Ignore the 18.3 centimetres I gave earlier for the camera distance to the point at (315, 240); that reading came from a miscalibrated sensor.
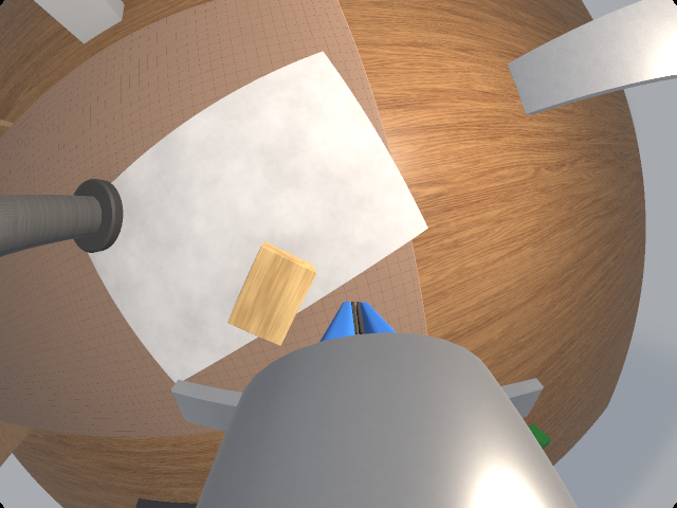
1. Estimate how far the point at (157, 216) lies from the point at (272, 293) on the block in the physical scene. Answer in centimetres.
roughly 16.5 cm
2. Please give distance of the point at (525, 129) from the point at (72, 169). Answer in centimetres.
175.6 cm or so.
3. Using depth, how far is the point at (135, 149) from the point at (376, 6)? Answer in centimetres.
roughly 129.4 cm
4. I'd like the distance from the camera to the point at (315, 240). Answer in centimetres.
28.6 cm from the camera.
